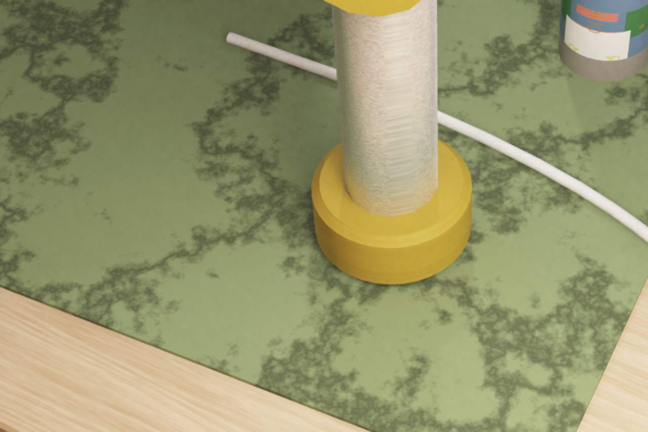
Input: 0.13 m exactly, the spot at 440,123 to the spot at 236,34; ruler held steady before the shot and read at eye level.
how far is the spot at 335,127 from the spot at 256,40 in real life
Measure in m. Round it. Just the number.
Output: 0.08
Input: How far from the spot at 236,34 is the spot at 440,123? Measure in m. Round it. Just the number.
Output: 0.13
